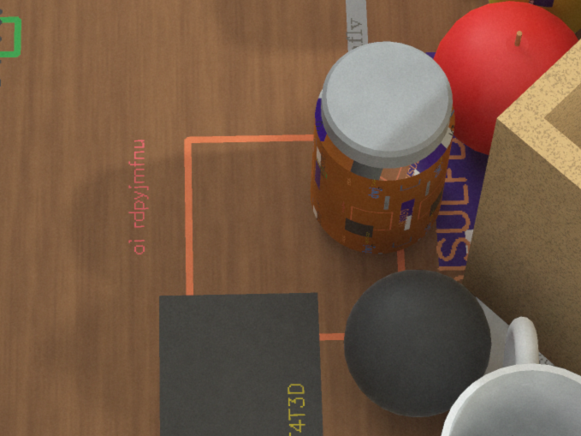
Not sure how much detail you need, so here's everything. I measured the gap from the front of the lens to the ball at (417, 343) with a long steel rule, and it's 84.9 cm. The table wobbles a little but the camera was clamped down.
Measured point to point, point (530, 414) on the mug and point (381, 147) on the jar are 10.9 cm apart.
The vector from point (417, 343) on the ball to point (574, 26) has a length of 17.4 cm.
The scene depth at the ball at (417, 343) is 84.9 cm.
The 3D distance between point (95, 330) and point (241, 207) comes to 7.6 cm.
